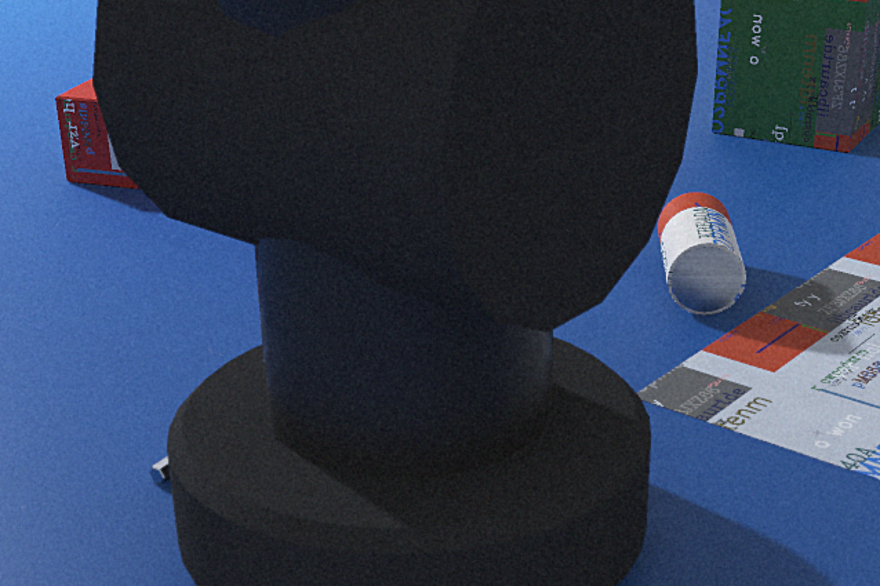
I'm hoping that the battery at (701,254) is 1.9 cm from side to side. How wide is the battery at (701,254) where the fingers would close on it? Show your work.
Depth ≈ 49.7 cm
Opposite edges: (663, 262), (737, 244)
Apparent span = √((737 - 663)² + (262 - 244)²) = 76 px
Focal length ≈ 1500 px
Physical span = depth · apparent span / focal length = 49.7 · 76 / 1500 = 2.5 cm
